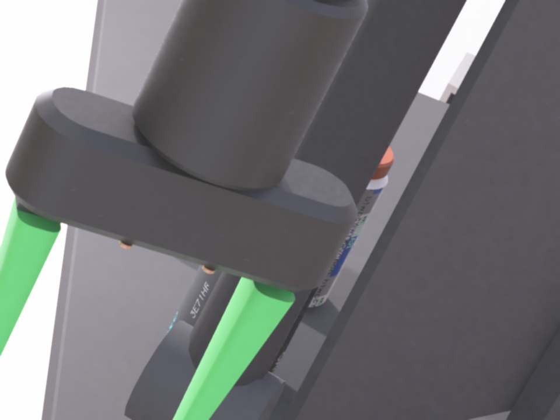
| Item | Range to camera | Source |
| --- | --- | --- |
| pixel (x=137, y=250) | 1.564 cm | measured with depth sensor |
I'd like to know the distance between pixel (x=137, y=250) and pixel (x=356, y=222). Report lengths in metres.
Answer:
0.17 meters.
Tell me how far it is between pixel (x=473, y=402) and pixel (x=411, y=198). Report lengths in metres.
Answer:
0.261 meters.
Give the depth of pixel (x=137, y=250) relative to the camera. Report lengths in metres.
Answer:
It looks closer to 1.564 meters, so I'd double-check that 1.564 cm.
